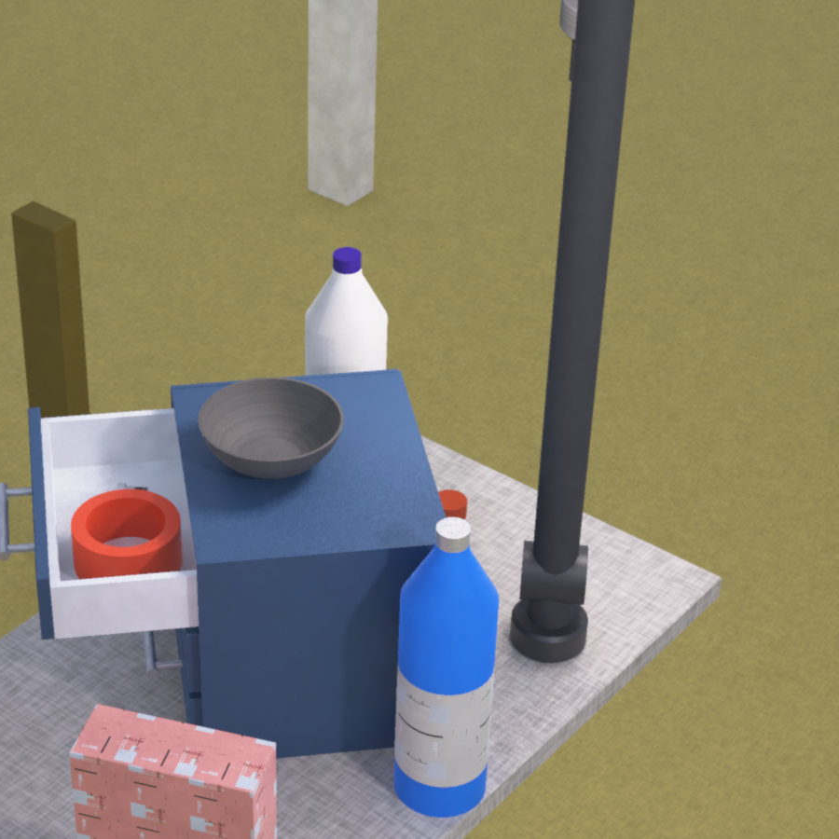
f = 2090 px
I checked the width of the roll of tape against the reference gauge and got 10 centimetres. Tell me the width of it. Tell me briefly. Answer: 10 centimetres wide.
